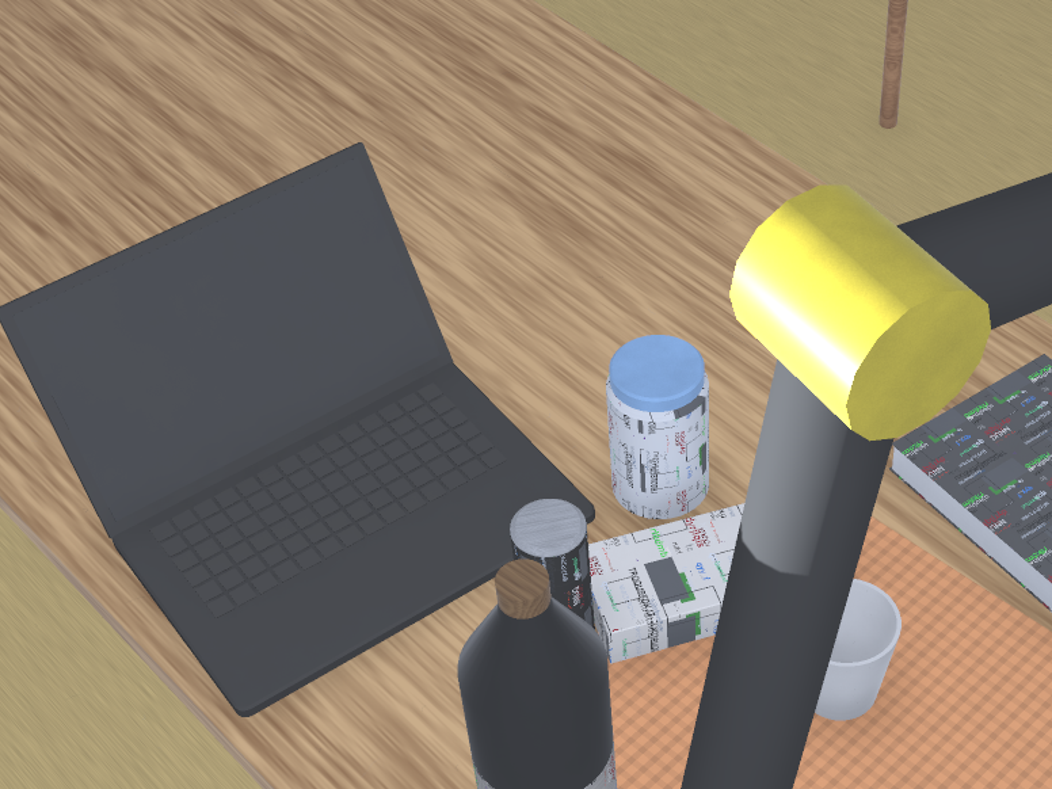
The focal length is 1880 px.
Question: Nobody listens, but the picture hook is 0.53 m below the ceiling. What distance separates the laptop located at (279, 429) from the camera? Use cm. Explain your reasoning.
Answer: Real span: about 31.6 cm
Edges: (102, 523), (439, 331)
Span in pixels = sqrt((439 - 102)^2 + (523 - 331)^2) = 388 px
Depth = focal length * real span / span in pixels = 1880 * 31.6 / 388 = 153.1 cm
